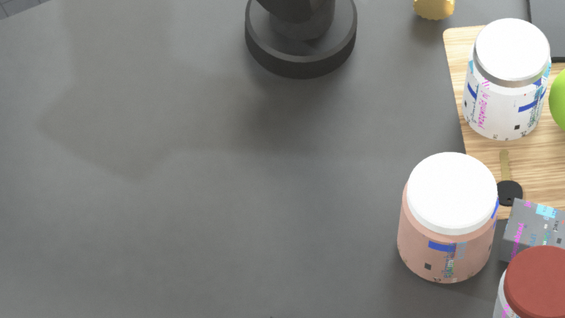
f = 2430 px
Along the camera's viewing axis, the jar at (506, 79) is 2.12 m out.
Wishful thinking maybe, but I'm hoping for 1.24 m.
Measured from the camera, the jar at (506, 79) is 2.12 m away.
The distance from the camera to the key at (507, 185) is 2.17 m.
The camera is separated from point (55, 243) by 2.13 m.
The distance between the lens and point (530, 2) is 2.28 m.
